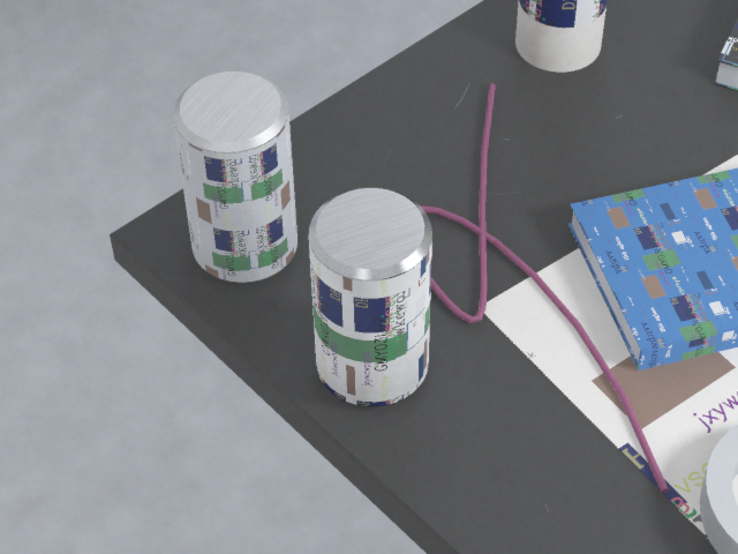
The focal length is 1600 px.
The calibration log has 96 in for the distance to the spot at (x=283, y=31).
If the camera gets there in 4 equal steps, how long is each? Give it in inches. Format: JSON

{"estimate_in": 24}

